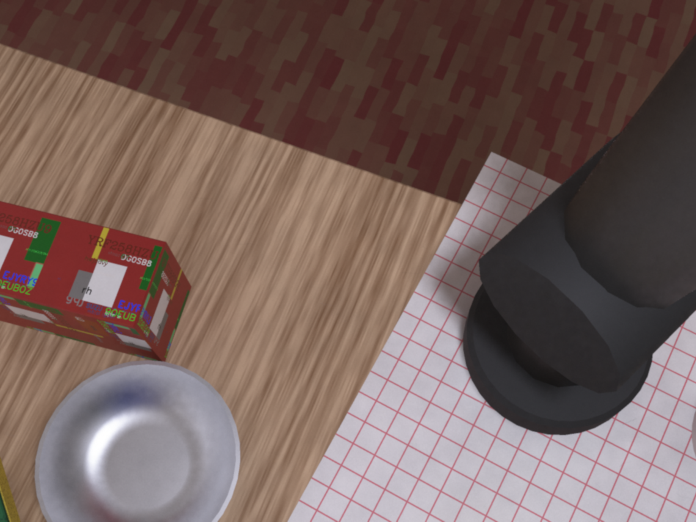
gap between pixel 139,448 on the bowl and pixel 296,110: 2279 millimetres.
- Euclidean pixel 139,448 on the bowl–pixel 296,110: 2279 millimetres
